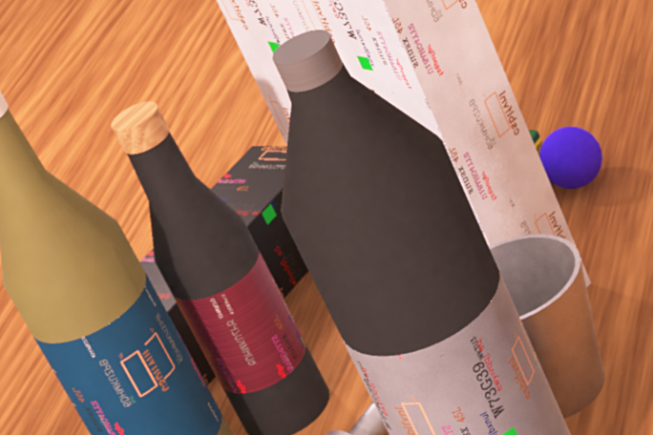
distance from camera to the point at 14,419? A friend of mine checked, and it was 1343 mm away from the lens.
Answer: 1343 mm
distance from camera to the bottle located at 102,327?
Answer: 1085 mm
